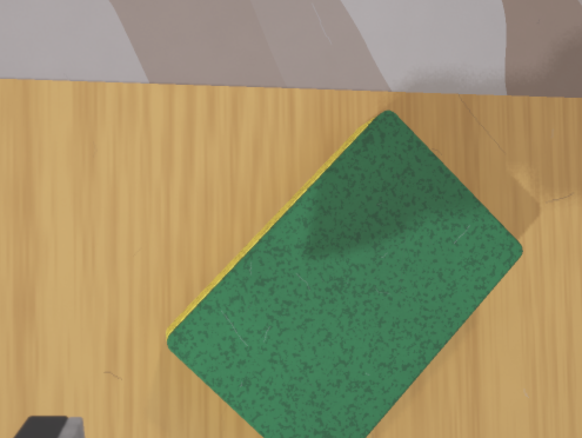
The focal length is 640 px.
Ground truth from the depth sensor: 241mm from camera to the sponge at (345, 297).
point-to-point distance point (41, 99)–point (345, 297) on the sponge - 142mm
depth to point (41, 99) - 254mm
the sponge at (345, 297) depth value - 241mm
